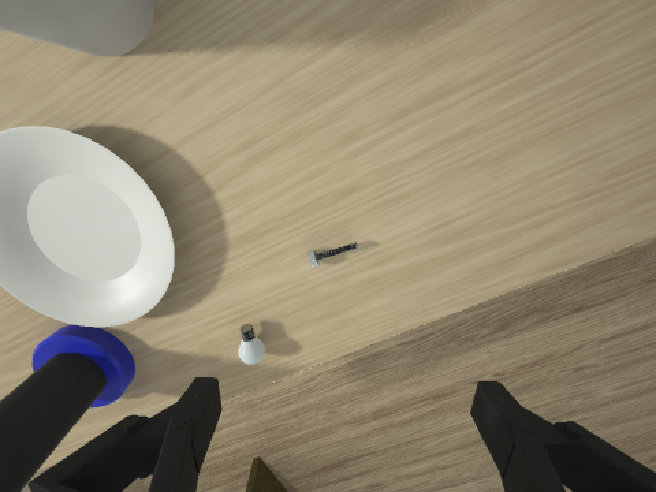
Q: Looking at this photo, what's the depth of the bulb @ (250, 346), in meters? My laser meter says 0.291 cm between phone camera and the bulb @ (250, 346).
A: About 0.291 meters, going by the photo. Is 0.291 cm a typo?
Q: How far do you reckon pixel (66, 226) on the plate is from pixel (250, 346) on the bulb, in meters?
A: 0.188 meters
